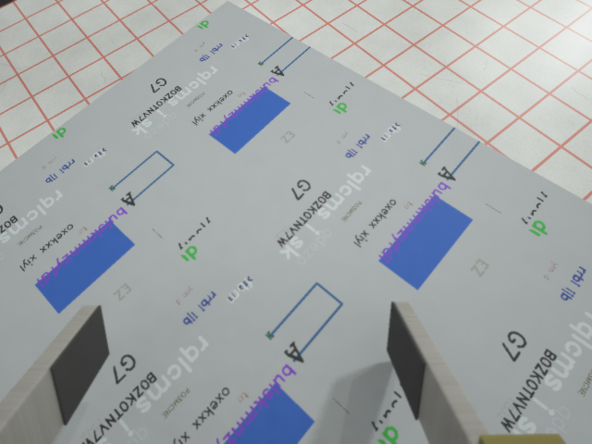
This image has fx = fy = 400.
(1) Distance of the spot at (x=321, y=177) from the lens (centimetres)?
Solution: The depth is 17.2 cm.
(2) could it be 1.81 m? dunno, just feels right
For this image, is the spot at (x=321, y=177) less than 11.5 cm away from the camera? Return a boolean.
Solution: False
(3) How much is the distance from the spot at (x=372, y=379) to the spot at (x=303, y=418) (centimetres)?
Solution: 2.6 cm or so.
